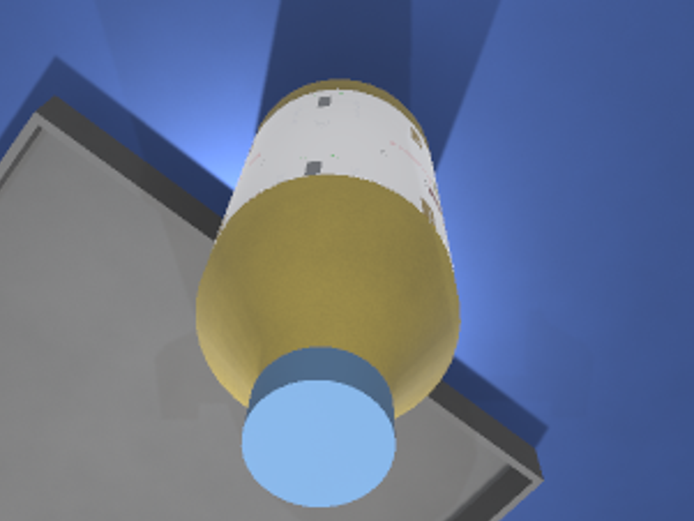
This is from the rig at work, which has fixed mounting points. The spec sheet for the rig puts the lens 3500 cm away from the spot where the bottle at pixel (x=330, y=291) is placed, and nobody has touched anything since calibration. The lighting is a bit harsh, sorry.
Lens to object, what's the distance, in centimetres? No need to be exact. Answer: It looks closer to 20 cm, so I'd double-check that 3500 cm.
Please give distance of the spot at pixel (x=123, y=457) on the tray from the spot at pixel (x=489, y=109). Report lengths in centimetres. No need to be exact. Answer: 20 cm
